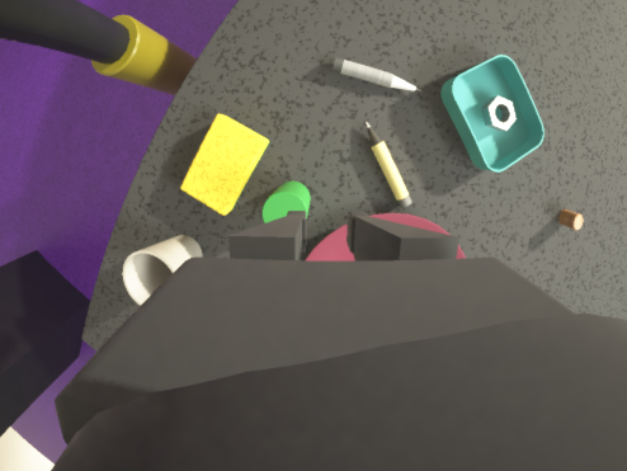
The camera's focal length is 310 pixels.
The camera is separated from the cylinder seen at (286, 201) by 28.4 centimeters.
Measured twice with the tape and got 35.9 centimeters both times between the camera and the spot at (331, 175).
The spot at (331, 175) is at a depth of 35.9 centimeters.
